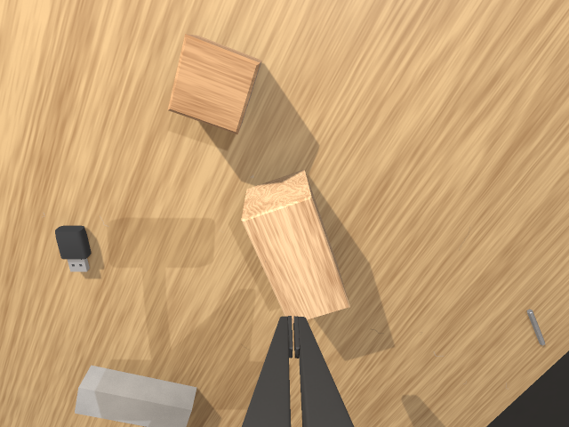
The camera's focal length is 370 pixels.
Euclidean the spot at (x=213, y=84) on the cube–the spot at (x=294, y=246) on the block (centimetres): 9.9
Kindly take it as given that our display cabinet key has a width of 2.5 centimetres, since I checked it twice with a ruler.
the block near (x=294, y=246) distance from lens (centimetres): 21.5
